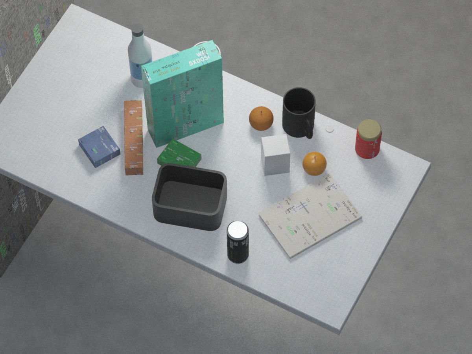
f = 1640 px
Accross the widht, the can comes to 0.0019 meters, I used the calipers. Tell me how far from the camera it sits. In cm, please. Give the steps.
0.0019 meters can't be right, so I'll go by the picture.
True span ≈ 5.2 cm
Endpoints: (227, 242), (248, 242)
Span in pixels = 248 − 227 = 21 px
Distance = focal length × true span / span in pixels = 1640 × 5.2 / 21 = 406.1 cm
